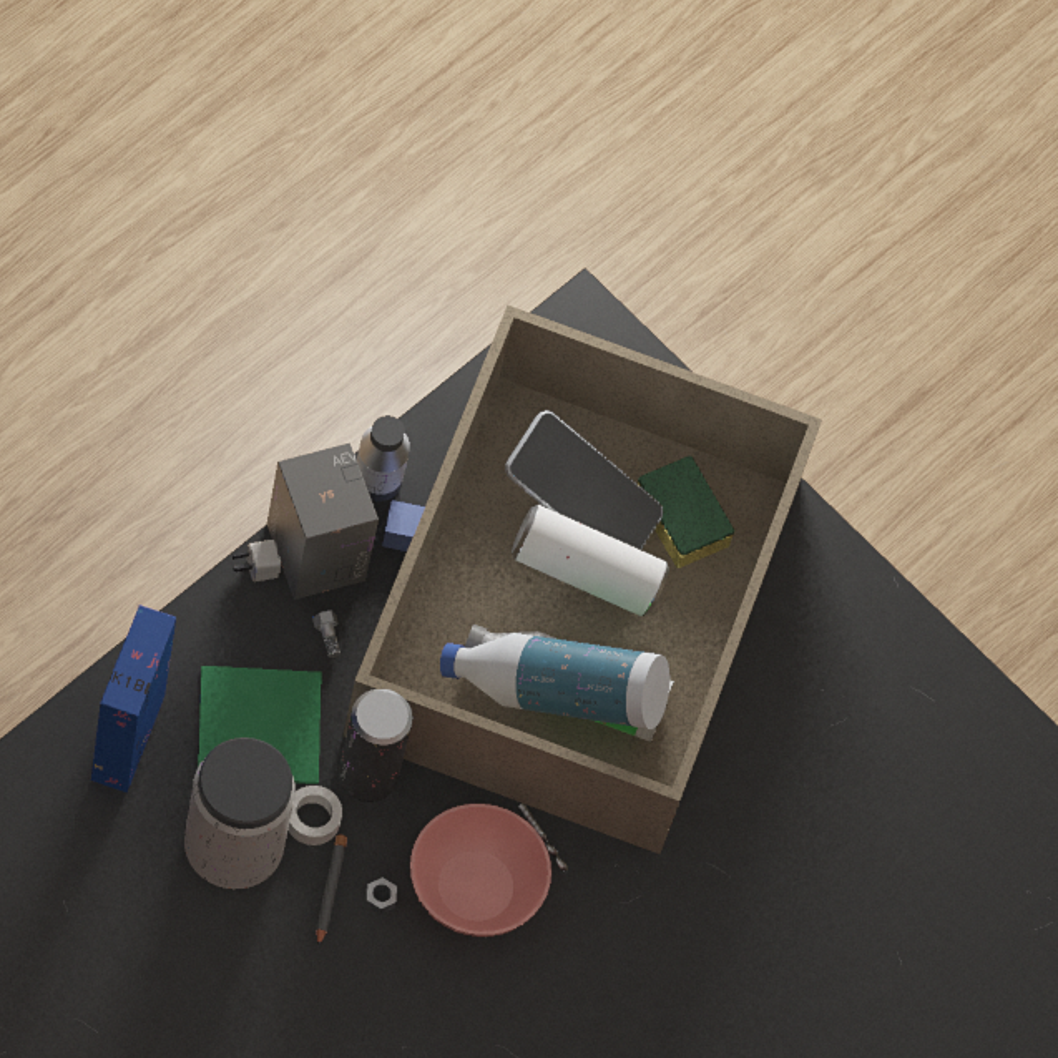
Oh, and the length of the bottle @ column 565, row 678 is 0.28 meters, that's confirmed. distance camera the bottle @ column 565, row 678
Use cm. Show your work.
Real size = 28.0 cm (your figure)
Endpoints: (440, 659), (668, 694)
Size in the image = √((668 − 440)² + (694 − 659)²) = 231 px
Focal length ≈ 5700 px
Distance = focal length × real size / size in the image = 5700 × 28.0 / 231 = 690.9 cm
